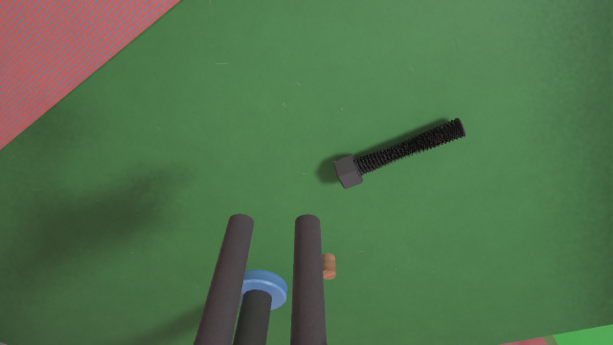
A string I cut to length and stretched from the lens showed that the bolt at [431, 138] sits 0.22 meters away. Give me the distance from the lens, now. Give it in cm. 22
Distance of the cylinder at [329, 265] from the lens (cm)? 32
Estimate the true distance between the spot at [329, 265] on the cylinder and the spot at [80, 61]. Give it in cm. 86.5
